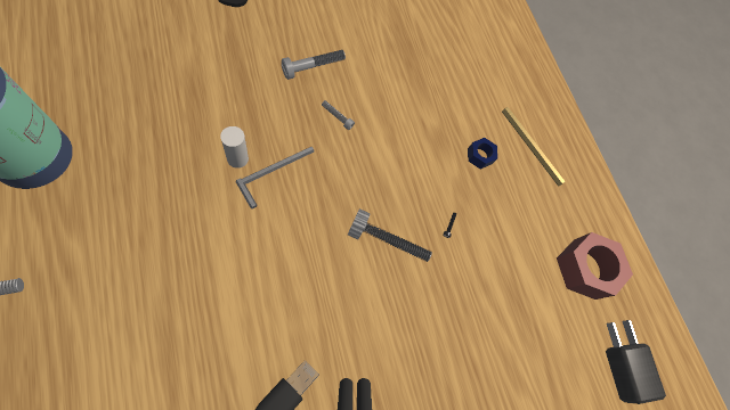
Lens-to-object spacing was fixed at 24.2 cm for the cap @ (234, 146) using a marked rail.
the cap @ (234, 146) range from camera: 24.2 cm
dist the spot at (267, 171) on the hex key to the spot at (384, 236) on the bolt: 8.4 cm
